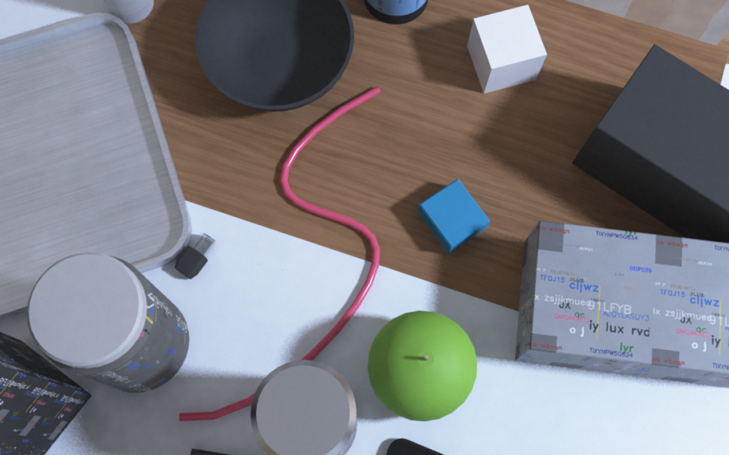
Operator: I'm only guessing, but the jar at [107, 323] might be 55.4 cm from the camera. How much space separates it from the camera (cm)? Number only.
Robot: 53.9
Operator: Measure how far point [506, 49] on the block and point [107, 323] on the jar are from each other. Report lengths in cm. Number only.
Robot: 37.2
